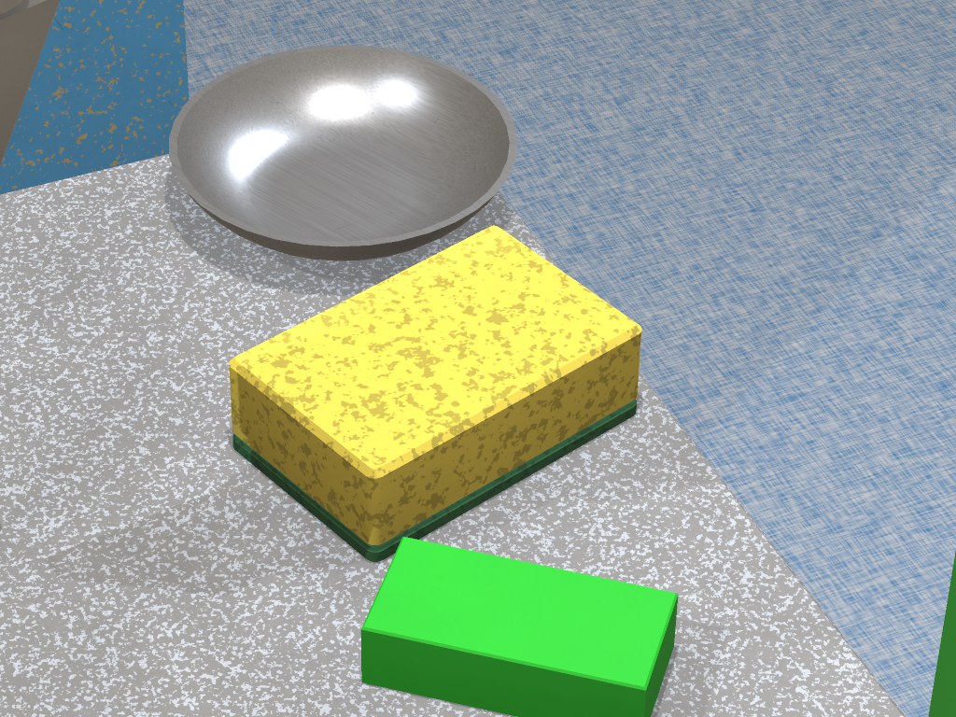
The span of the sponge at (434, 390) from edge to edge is 8.1 cm.
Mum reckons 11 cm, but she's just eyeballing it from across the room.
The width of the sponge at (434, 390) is 8.1 cm.
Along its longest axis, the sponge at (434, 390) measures 12.2 cm.
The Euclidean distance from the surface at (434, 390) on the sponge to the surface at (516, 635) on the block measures 9.8 cm.
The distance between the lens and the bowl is 106.6 cm.
